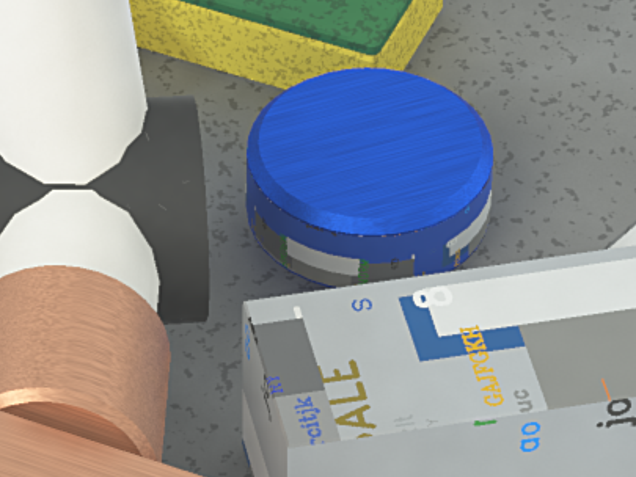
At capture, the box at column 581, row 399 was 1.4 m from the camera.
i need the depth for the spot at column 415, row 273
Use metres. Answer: 1.51 m
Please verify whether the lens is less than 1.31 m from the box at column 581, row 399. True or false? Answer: False
